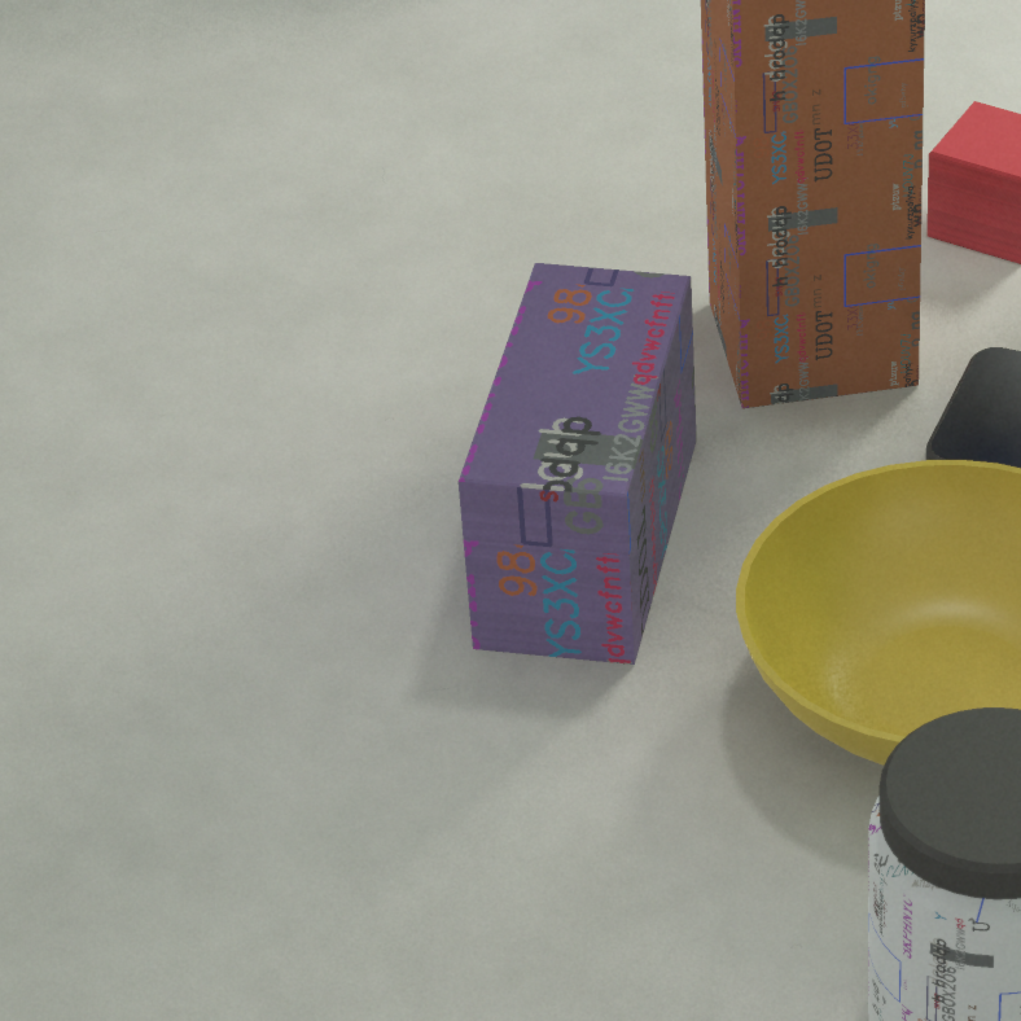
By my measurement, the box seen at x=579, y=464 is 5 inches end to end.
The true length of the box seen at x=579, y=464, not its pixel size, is 5 inches.
